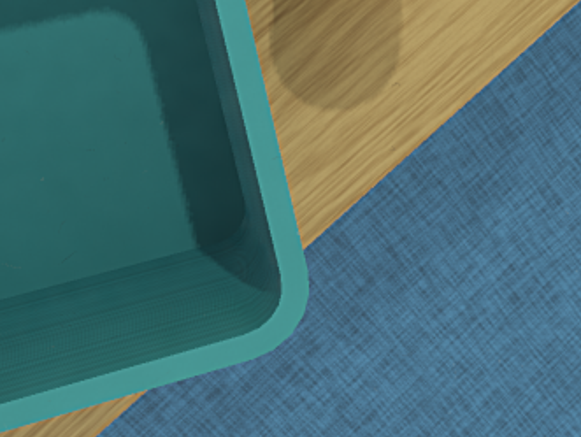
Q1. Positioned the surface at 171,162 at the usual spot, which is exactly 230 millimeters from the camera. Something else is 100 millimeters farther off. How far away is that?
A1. 330 millimeters.

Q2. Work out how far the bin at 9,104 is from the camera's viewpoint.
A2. About 222 millimeters.

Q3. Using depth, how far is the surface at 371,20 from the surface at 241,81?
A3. About 80 millimeters.

